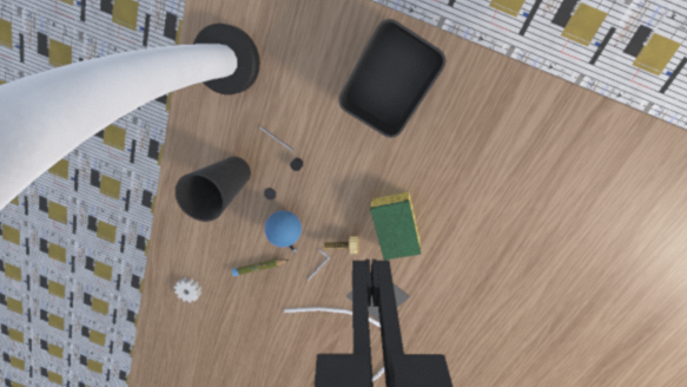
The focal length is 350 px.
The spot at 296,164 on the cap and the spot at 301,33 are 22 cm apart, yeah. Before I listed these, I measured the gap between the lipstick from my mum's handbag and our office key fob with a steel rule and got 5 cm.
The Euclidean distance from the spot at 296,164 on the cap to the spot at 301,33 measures 22 cm.
